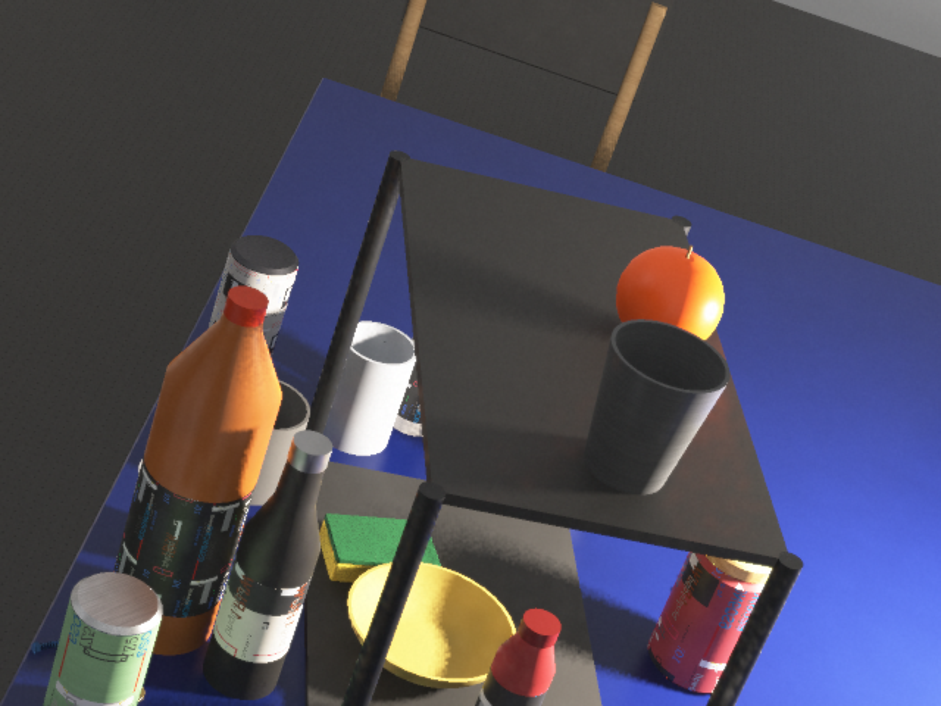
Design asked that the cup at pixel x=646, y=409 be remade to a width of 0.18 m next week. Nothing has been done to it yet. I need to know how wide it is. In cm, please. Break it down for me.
Distance from the camera ~ 134.9 cm
Edges: (602, 378), (693, 436)
Span in the image = sqrt((693 - 602)**2 + (436 - 378)**2) = 108 px
Focal length ~ 2030 px
Actual span = distance from the camera * span in the image / focal length = 134.9 * 108 / 2030 = 7.2 cm
